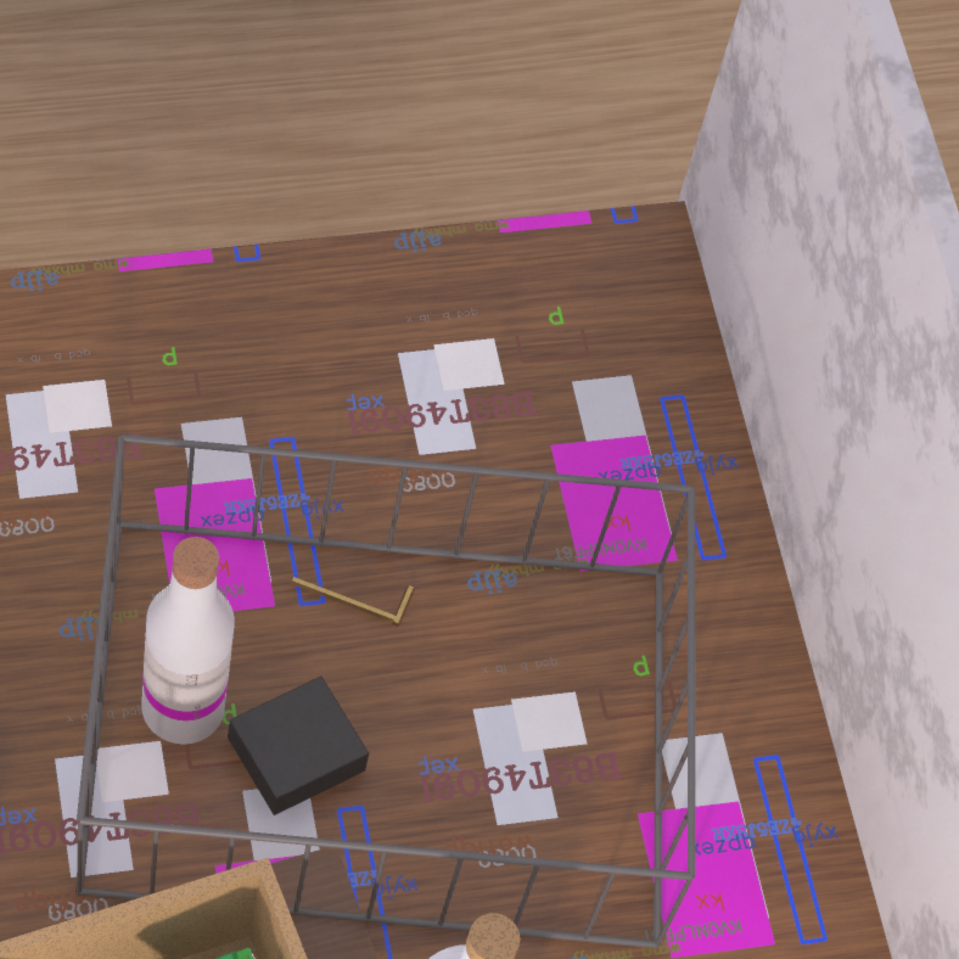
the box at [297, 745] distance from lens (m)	2.1
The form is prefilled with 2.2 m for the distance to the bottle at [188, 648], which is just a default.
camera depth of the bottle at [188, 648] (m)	2
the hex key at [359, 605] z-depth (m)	2.18
